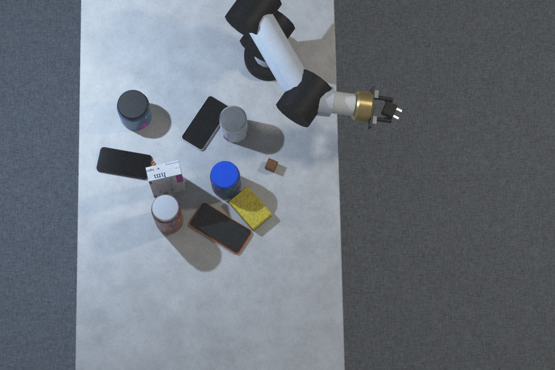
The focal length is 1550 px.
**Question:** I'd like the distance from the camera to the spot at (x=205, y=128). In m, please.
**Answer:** about 4.25 m

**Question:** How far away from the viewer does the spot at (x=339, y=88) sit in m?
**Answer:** about 5.01 m

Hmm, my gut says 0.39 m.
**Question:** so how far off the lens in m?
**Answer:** about 5.01 m

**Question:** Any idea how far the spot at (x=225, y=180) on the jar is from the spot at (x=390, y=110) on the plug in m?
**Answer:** about 0.47 m

